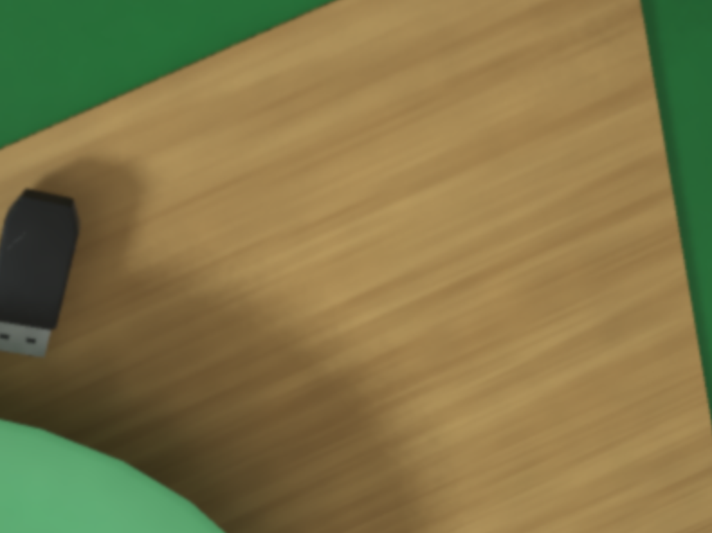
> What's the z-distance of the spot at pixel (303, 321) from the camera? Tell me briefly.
Close to 205 mm.
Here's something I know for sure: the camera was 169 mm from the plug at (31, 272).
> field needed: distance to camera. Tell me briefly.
The camera is 169 mm from the plug at (31, 272).
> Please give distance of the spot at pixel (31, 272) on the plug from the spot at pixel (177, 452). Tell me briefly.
I get 71 mm.
